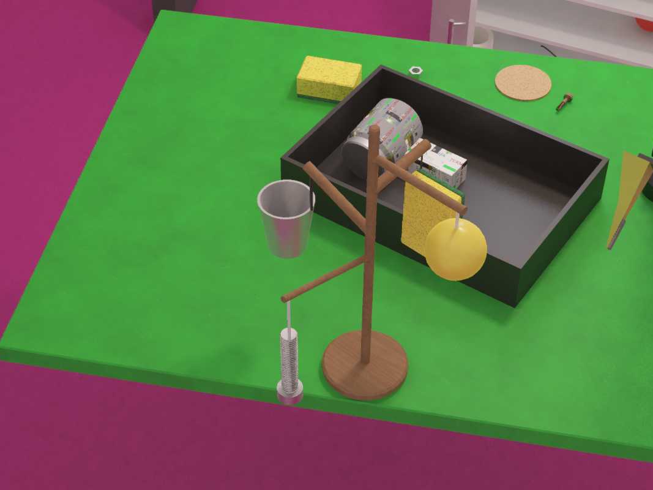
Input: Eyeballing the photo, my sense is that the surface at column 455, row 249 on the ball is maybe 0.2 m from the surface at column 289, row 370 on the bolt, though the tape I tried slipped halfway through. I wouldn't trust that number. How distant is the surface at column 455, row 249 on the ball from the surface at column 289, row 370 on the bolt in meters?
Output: 0.3
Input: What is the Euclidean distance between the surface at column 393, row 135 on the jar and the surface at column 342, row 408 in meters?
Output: 0.4
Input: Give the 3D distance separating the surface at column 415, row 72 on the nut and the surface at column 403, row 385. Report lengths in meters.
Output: 0.6
